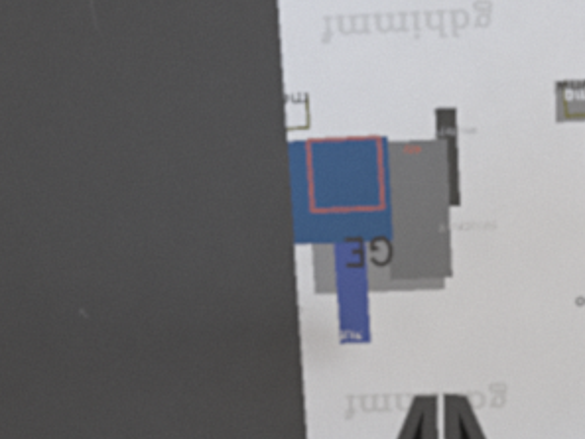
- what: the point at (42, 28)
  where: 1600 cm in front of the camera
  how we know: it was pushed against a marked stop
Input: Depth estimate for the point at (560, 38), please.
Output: 14.5 cm, roughly.
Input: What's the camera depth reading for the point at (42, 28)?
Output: About 16.1 cm, going by the photo. Is 1600 cm a typo?
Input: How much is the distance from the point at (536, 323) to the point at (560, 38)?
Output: Straight line: 5.3 cm.
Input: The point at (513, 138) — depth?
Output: 15 cm.
